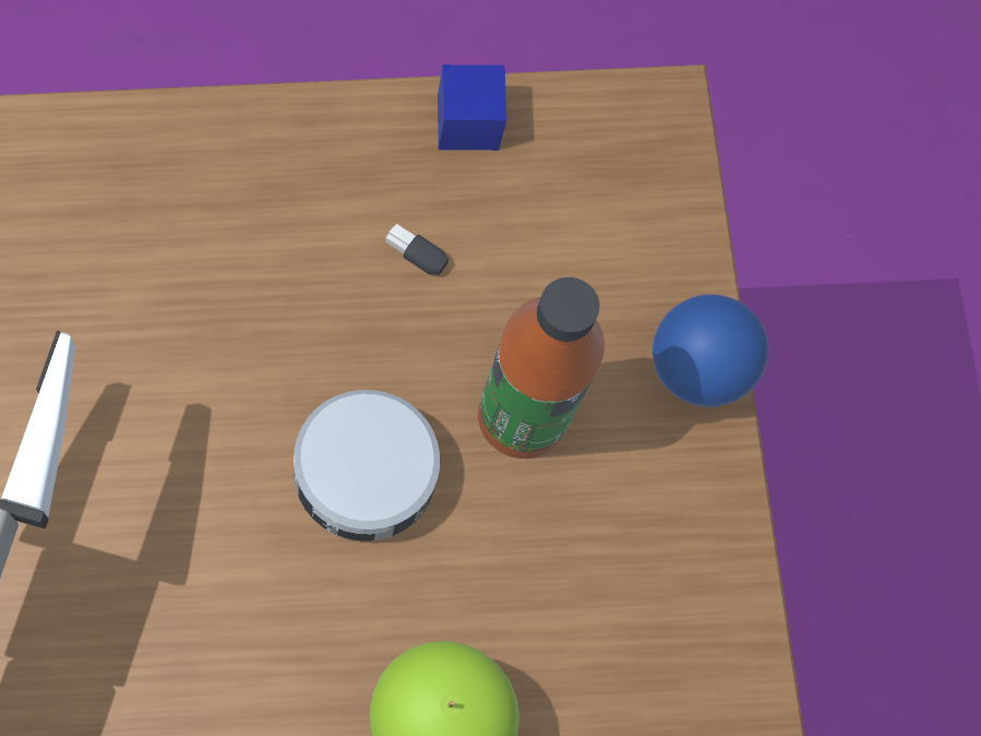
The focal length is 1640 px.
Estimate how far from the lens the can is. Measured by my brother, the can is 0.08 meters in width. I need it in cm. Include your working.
Physical size ≈ 8.0 cm (as stated)
Opposite edges: (294, 465), (439, 465)
Size in pixels = 439 - 294 = 145 px
Depth = focal length · physical size / size in pixels = 1640 · 8.0 / 145 = 90.5 cm
